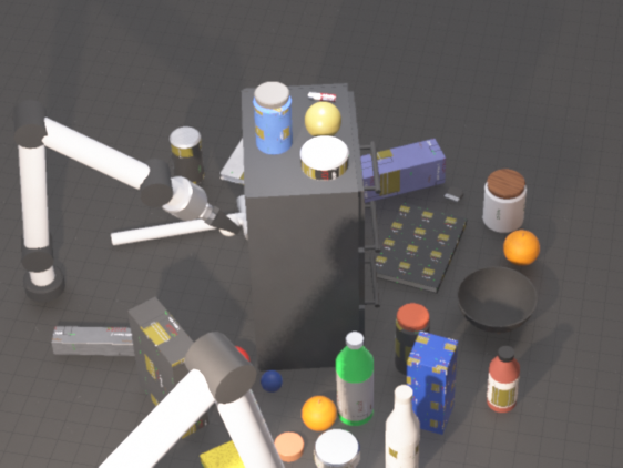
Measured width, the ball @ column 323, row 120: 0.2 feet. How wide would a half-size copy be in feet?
That would be 0.1 feet.

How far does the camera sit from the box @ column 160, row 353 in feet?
Depth: 9.1 feet.

